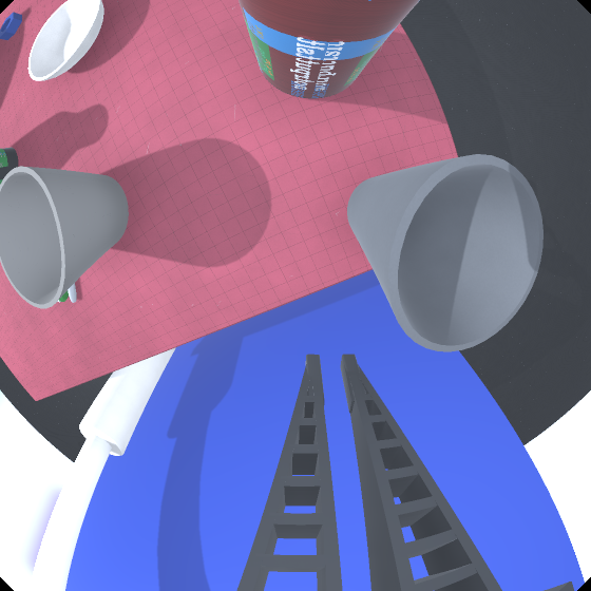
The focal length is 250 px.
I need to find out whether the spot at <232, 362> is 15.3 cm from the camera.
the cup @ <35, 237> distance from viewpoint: 11.1 cm.
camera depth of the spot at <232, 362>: 53.7 cm.
